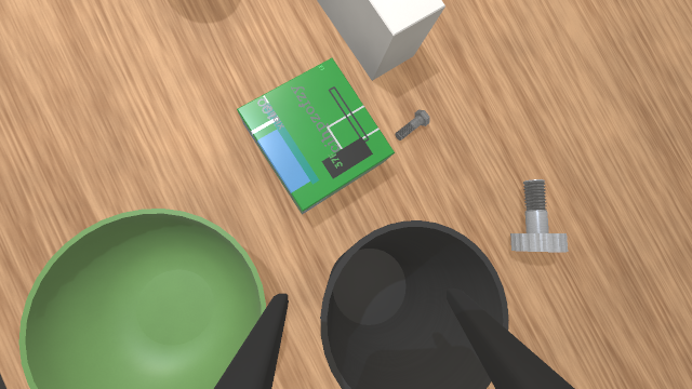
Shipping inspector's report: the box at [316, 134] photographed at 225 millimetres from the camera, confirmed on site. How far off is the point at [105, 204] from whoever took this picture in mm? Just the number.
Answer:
230
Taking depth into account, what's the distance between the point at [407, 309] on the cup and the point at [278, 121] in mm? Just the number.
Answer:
161
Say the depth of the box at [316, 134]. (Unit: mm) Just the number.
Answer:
225
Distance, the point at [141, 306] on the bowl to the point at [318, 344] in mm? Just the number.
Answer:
124
